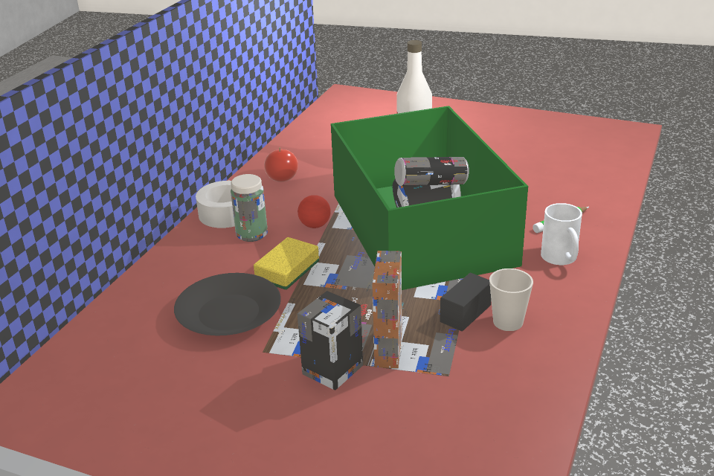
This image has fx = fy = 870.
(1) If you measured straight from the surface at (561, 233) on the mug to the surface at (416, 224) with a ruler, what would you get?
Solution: Roughly 0.9 feet.
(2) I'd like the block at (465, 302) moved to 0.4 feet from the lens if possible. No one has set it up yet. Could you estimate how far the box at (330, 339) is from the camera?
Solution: Roughly 4.3 feet.
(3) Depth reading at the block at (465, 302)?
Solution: Roughly 4.7 feet.
